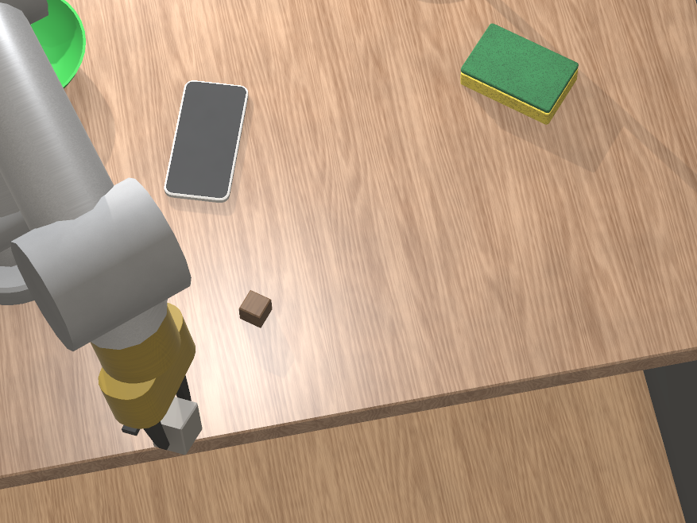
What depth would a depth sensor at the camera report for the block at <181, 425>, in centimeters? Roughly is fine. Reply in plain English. 230cm from the camera.
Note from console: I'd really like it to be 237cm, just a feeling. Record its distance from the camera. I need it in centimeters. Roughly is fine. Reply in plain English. The camera is 230cm from the block at <181, 425>.
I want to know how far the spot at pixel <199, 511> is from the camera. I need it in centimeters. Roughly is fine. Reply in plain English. Somewhere near 344cm.
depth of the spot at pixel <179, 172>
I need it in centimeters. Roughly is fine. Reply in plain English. 271cm or so.
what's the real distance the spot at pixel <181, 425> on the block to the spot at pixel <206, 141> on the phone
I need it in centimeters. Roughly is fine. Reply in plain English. Around 51cm, point to point.
